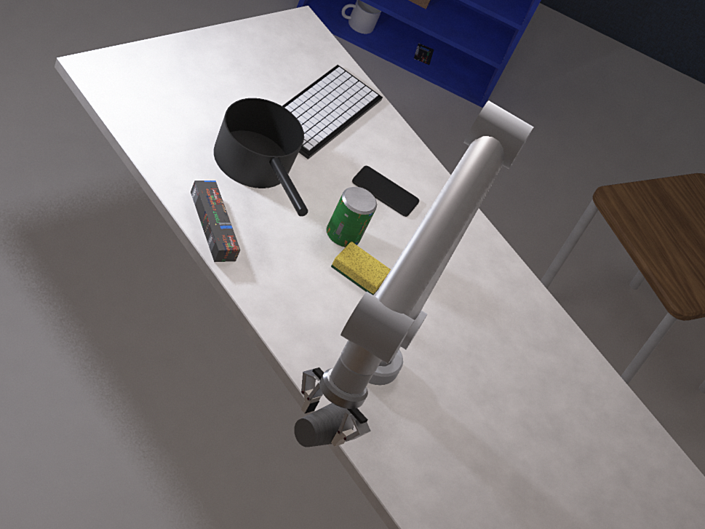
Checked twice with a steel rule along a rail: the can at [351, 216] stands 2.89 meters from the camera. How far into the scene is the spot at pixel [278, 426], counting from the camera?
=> 3.53 meters
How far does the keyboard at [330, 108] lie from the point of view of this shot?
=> 3.18 meters
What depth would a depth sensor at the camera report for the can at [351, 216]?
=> 2.89 meters
